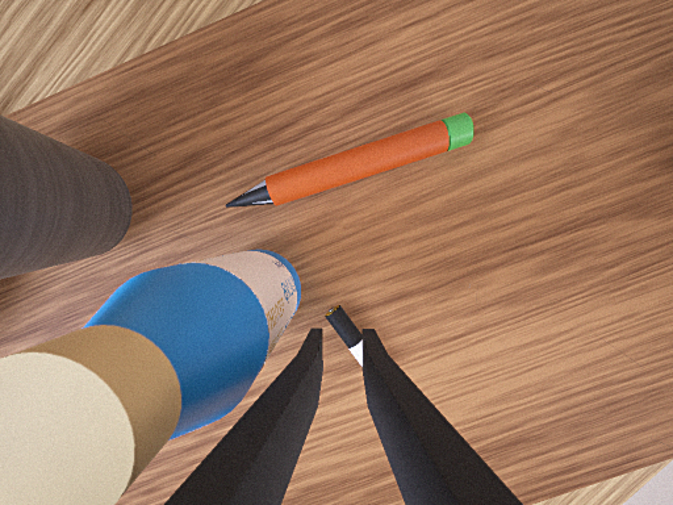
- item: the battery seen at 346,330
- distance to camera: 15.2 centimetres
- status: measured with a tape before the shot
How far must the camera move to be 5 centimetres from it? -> 10.2 centimetres
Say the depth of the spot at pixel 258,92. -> 15.4 centimetres
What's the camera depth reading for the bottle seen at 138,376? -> 4.9 centimetres
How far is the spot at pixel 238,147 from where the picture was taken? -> 15.7 centimetres
